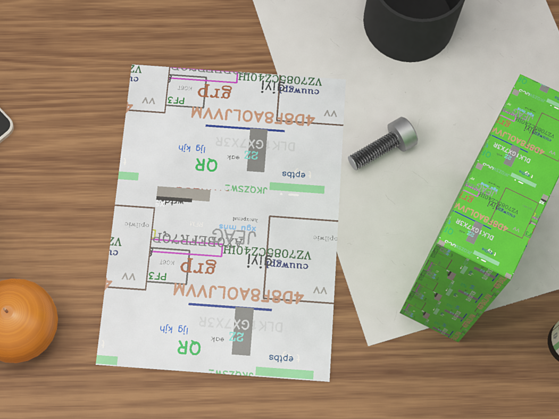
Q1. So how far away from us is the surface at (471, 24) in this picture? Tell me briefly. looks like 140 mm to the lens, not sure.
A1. It's 1133 mm away.

